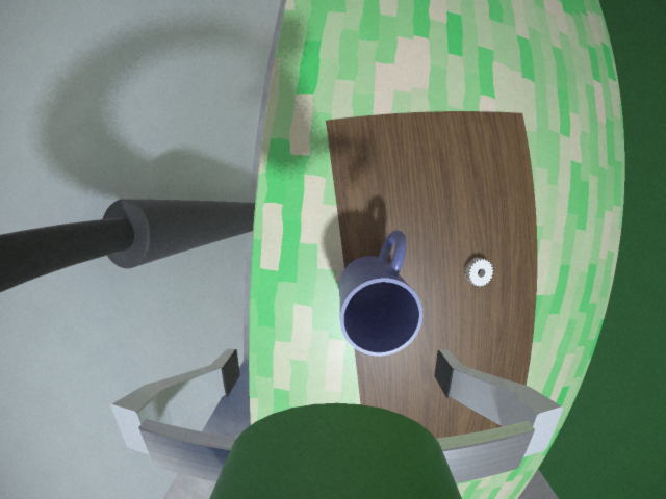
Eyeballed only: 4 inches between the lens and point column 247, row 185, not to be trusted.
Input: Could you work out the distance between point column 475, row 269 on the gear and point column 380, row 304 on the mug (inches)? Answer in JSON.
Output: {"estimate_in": 4.7}
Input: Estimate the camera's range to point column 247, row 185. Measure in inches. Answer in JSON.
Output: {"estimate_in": 41}
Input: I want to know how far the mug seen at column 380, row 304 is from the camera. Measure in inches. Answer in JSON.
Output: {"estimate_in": 13.3}
